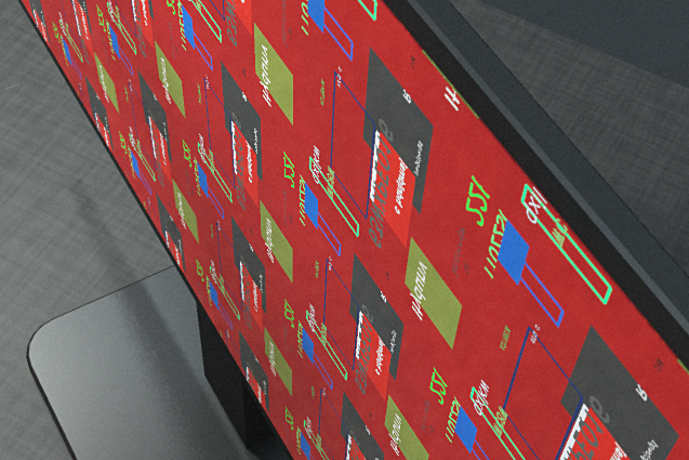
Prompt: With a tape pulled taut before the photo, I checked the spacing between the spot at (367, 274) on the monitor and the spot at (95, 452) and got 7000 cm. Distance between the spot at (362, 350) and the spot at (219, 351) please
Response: 28.1 cm.

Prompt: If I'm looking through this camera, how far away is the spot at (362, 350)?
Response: 39.5 cm.

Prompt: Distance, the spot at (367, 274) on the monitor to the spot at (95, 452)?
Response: Roughly 39.3 cm. The 7000 cm figure must have the wrong number or unit.

